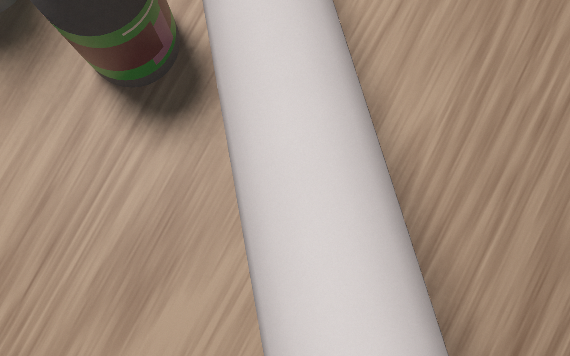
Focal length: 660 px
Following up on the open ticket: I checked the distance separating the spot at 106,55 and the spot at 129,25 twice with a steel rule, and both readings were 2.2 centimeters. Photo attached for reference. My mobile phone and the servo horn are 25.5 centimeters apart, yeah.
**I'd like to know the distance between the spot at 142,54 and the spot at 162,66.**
2.4 centimeters

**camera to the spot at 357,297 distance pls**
10.7 centimeters

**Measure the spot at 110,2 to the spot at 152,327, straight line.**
12.8 centimeters

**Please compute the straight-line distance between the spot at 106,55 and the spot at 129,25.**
2.2 centimeters

